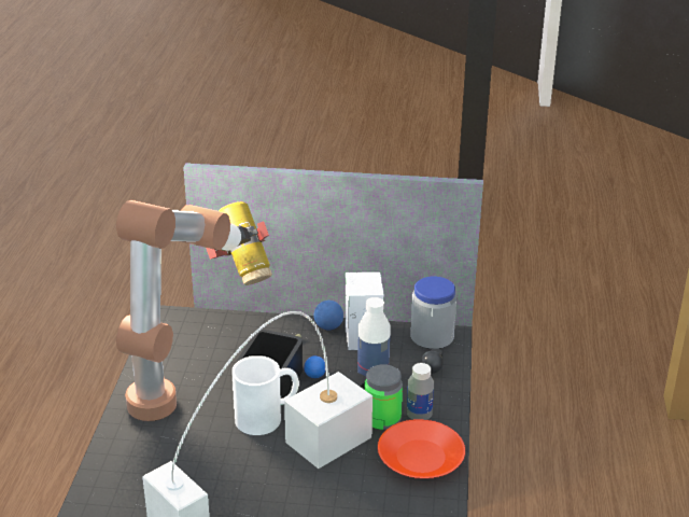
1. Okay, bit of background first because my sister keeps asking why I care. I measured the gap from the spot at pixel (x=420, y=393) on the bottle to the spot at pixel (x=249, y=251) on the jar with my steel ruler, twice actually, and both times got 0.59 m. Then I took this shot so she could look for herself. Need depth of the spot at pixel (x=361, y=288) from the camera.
2.65 m
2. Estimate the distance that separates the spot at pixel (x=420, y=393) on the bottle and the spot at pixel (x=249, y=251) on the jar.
0.59 m
